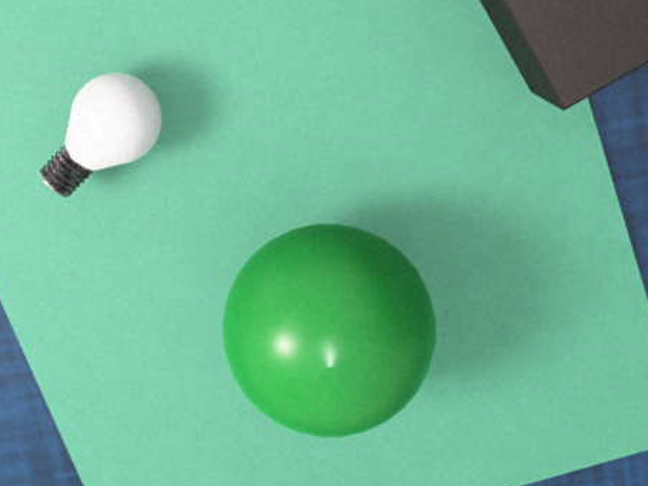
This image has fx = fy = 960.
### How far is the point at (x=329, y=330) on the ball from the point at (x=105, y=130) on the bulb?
9.6cm.

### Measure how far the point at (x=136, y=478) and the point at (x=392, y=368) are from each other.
13.4cm.

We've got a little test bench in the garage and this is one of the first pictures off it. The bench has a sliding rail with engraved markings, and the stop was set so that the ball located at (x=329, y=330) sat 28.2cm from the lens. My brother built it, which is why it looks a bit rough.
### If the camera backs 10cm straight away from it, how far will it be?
38.2cm.

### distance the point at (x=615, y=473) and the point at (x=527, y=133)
13.5cm.

